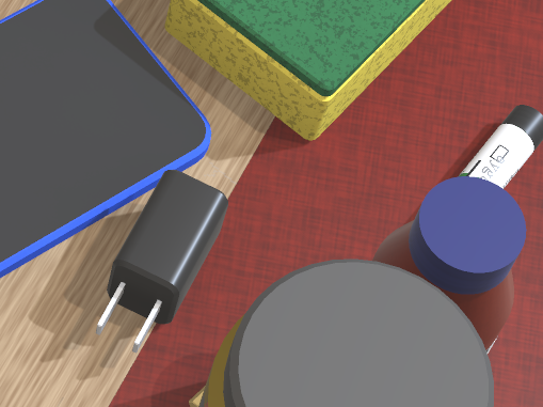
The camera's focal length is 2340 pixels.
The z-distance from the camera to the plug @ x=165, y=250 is 72 cm.
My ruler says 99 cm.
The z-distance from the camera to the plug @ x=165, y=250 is 99 cm.
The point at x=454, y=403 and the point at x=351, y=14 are 28 cm apart.
